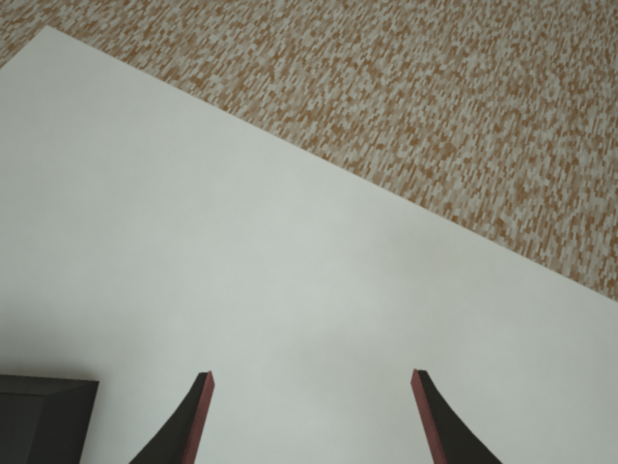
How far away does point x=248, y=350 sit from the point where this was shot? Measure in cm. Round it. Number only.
26
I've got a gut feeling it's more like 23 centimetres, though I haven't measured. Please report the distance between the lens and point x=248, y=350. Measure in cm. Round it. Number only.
26
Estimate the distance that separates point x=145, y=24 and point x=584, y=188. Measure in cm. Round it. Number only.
194
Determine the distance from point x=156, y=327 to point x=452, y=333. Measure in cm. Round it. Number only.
24
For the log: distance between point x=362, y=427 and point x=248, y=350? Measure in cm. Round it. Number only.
11
